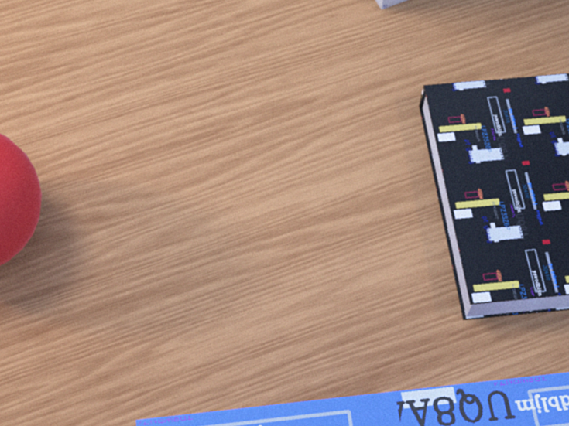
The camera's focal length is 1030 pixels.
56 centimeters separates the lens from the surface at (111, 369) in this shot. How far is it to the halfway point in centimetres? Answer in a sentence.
It works out to 28 centimeters.

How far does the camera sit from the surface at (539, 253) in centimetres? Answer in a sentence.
It's 57 centimeters away.

